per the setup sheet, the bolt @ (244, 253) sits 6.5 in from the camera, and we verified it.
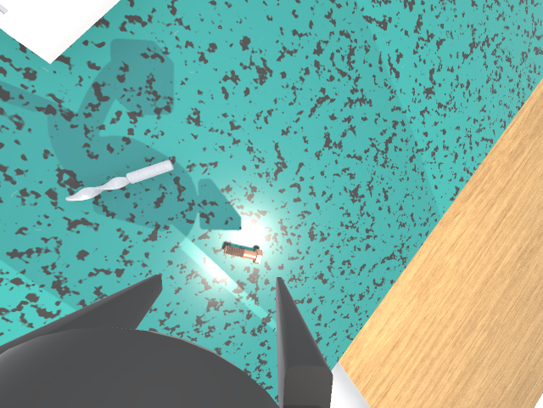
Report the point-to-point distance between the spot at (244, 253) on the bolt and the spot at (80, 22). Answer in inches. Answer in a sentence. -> It comes to 7.3 in.
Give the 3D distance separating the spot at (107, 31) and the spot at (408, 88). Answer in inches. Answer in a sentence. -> I get 10.4 in.
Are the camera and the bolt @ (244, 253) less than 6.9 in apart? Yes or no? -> Yes
